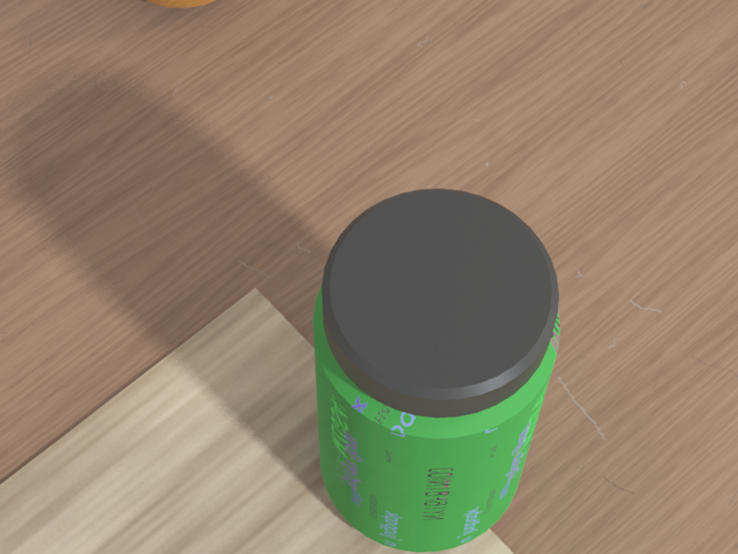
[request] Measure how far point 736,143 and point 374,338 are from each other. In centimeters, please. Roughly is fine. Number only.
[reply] 22
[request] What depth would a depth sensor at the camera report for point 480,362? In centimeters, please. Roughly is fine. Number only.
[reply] 34
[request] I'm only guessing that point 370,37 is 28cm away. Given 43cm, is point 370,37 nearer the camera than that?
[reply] No
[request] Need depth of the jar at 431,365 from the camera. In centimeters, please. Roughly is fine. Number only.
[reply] 34
